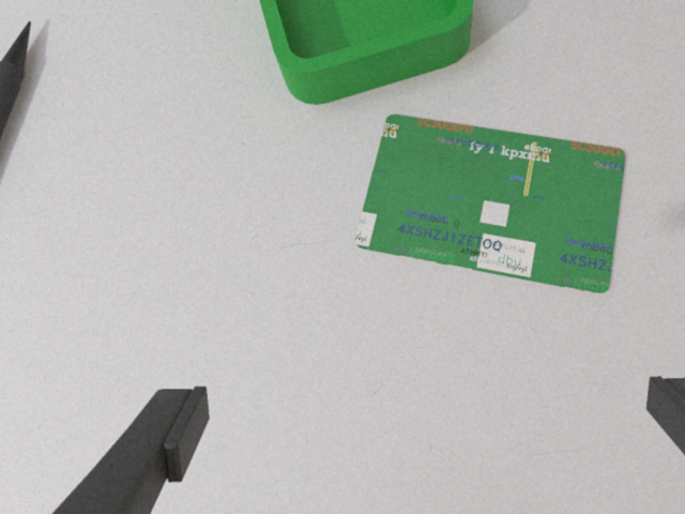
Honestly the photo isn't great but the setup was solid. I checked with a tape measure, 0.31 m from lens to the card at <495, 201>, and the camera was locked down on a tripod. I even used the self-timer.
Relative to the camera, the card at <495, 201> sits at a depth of 0.31 m.
